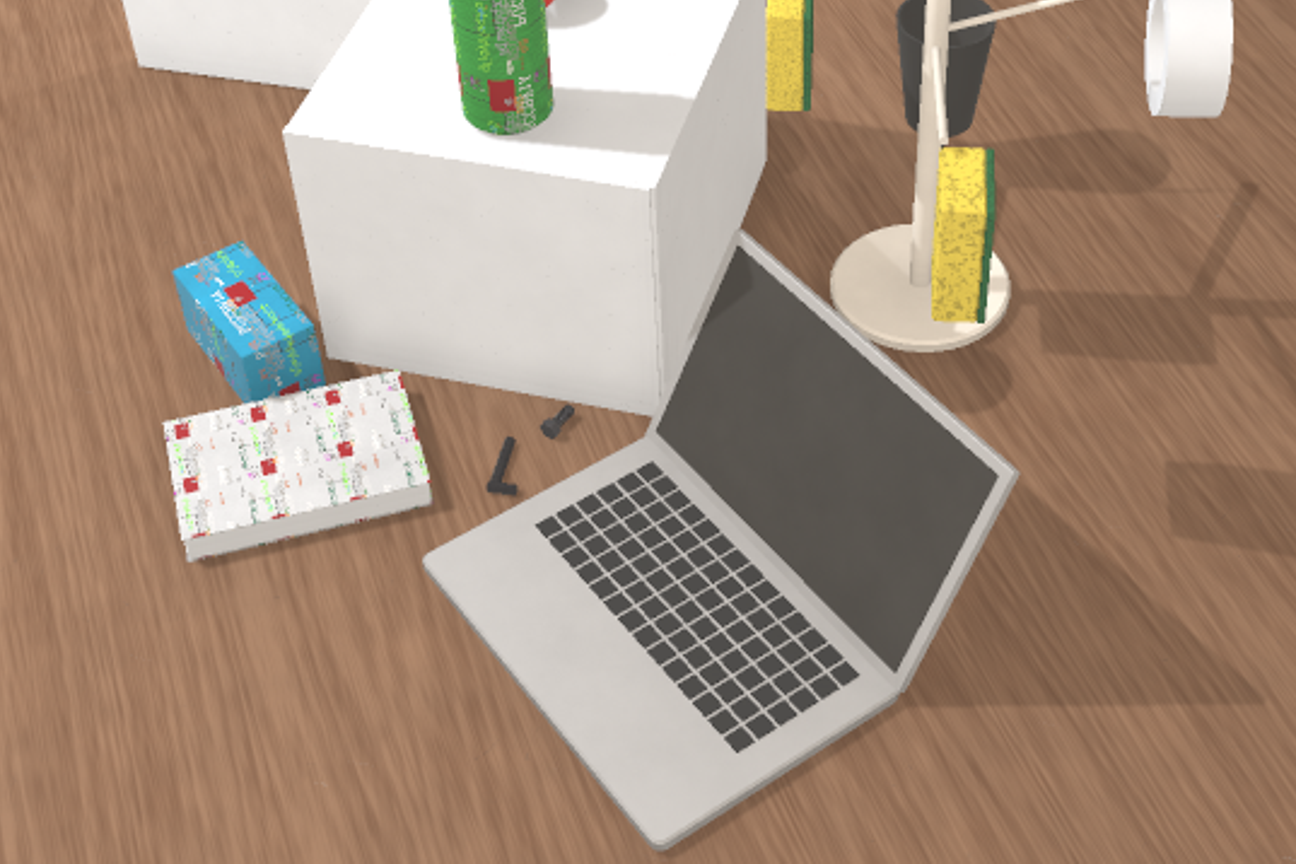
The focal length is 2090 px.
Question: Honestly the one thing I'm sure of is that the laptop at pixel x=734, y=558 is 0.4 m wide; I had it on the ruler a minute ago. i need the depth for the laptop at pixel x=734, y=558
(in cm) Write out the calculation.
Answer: Actual span = 40.0 cm (your figure)
Opposite edges: (560, 734), (904, 371)
Span in the image = √((904 − 560)² + (734 − 371)²) = 500 px
Depth = focal length × actual span / span in the image = 2090 × 40.0 / 500 = 167.2 cm
